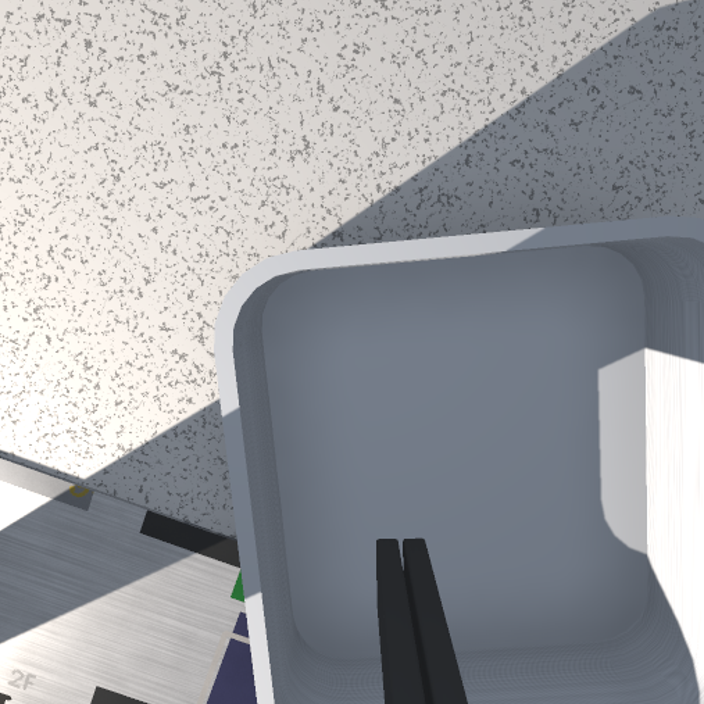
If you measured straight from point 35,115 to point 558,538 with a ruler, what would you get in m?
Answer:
About 0.314 m.
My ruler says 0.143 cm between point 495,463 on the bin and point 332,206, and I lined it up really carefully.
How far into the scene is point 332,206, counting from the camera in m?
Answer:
About 0.254 m.
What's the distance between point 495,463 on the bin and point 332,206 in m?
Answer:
I think there's been a mix-up: it looks like 0.143 m, not 0.143 cm.
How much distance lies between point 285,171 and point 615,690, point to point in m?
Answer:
About 0.273 m.
